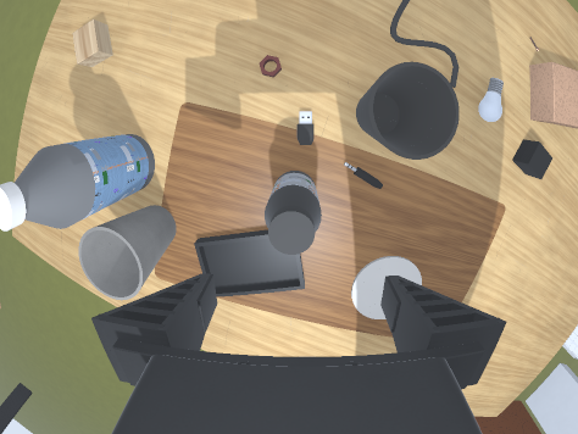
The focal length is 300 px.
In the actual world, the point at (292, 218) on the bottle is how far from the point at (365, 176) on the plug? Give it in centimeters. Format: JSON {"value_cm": 13.2}
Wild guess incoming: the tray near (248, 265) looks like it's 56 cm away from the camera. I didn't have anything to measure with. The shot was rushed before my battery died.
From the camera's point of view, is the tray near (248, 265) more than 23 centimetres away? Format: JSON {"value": true}
